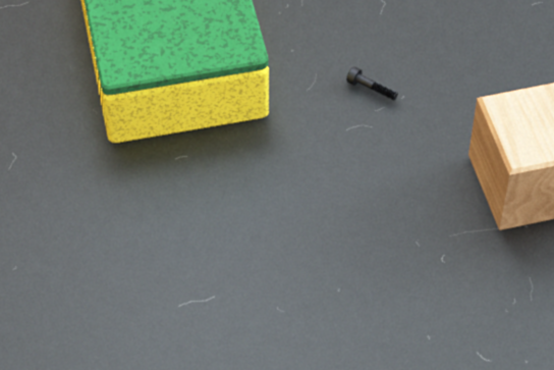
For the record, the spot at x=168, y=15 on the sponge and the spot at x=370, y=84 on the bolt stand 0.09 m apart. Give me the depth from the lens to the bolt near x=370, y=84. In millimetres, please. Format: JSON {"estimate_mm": 667}
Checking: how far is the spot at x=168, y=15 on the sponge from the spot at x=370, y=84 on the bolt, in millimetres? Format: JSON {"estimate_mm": 90}
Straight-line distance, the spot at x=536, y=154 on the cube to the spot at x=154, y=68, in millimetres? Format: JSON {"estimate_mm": 154}
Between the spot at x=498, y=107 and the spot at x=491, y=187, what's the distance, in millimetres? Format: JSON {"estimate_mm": 32}
